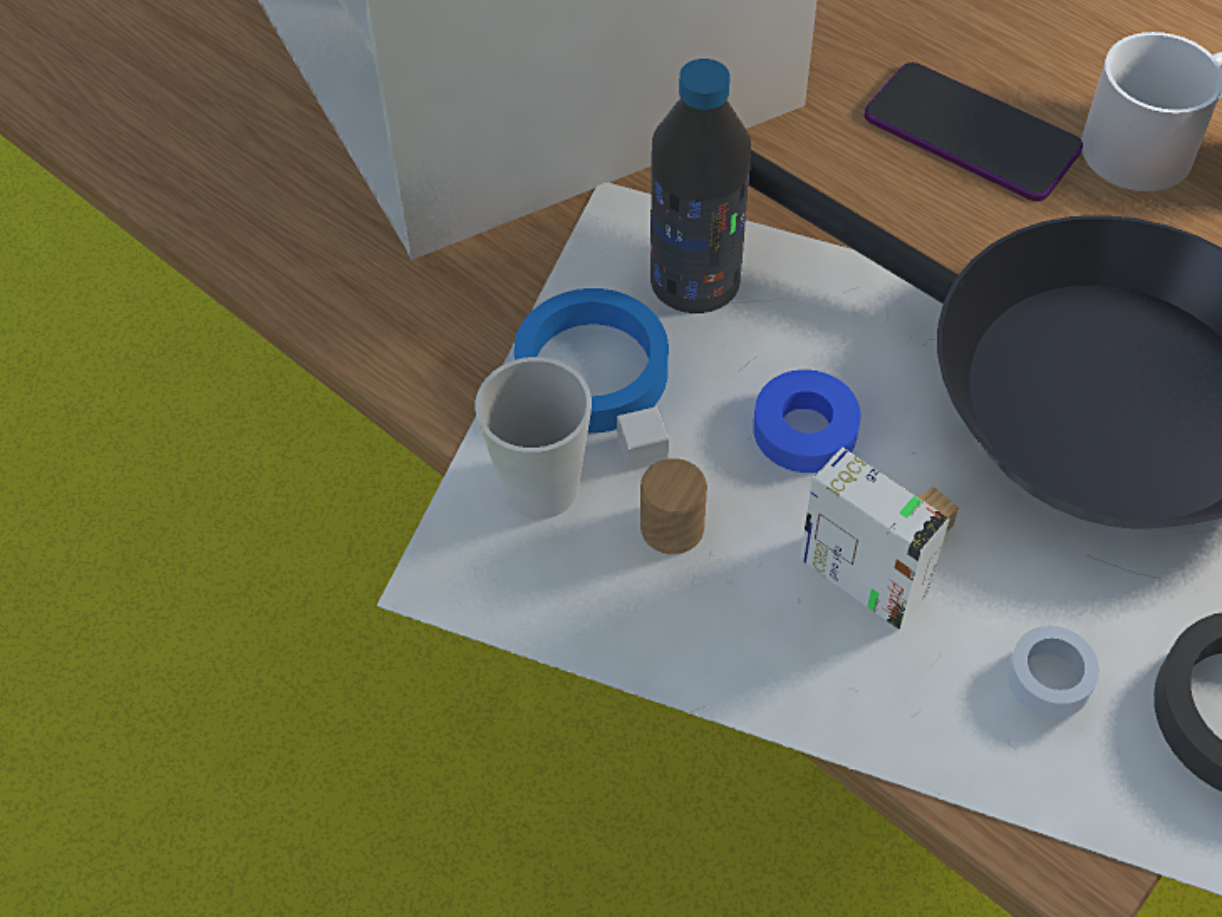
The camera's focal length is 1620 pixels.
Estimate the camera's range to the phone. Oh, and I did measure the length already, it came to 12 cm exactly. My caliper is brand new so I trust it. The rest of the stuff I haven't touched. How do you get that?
True span: about 12.0 cm, as given
Edge pixels: (883, 86), (1064, 173)
Apparent span = sqrt((1064 - 883)^2 + (173 - 86)^2) = 201 px
Distance = focal length * true span / apparent span = 1620 * 12.0 / 201 = 96.7 cm
